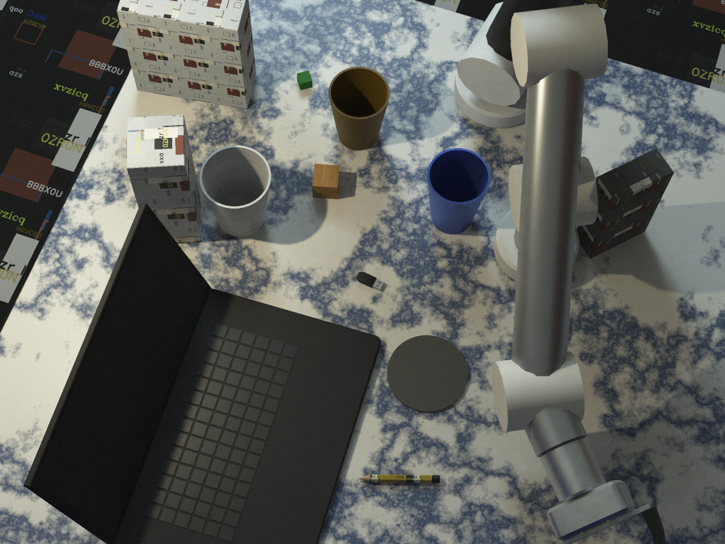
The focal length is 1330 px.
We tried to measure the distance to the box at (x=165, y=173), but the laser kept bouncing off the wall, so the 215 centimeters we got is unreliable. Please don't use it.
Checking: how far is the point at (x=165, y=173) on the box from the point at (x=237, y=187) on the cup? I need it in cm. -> about 20 centimeters
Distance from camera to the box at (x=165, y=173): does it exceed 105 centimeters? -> yep
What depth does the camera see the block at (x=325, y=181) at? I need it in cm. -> about 178 centimeters
